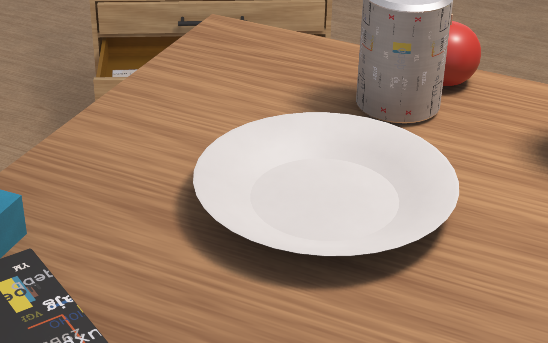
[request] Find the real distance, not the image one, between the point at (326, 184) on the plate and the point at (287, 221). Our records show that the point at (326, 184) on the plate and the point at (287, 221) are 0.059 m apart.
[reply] 0.059 m.
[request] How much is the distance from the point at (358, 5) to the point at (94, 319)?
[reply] About 2.779 m.
